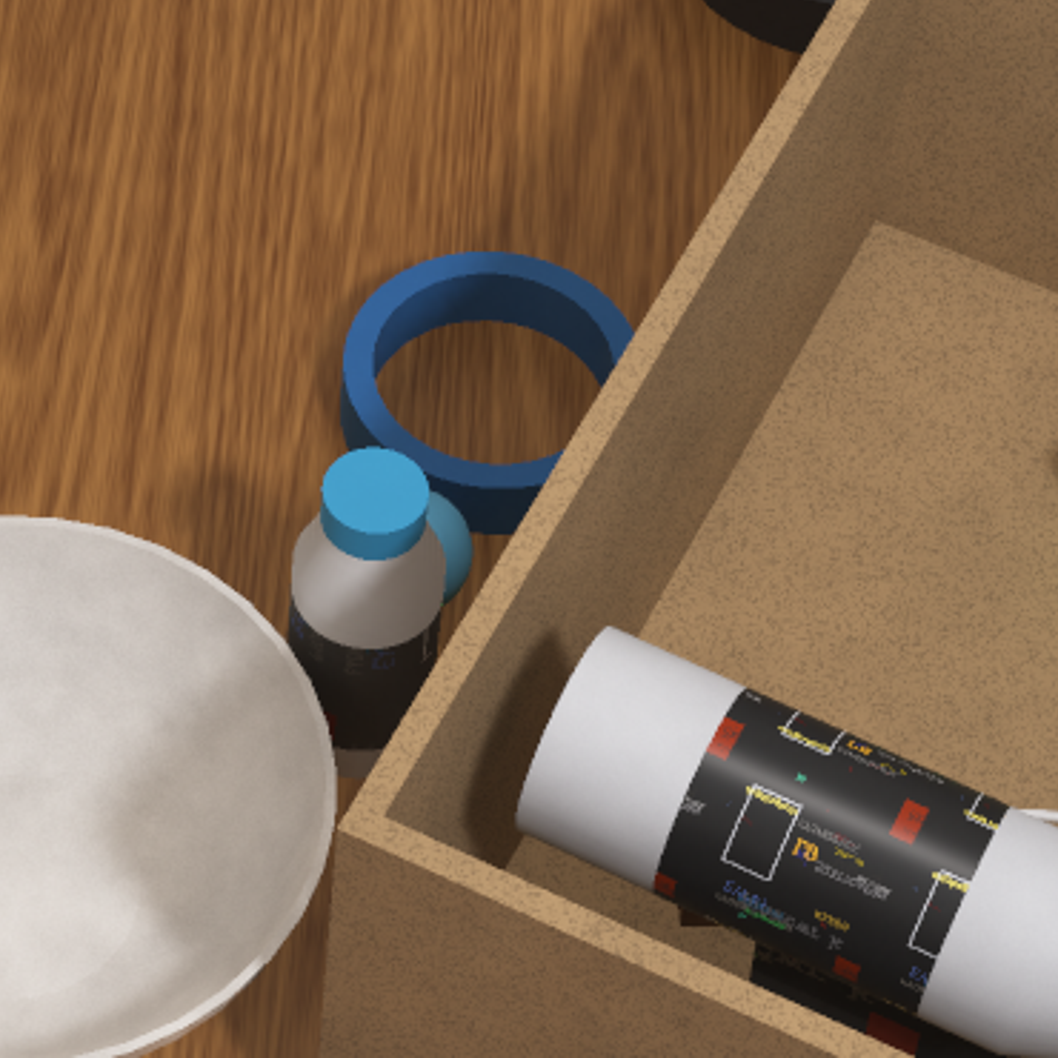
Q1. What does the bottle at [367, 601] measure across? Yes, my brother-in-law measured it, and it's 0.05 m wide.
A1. 0.05 m wide.

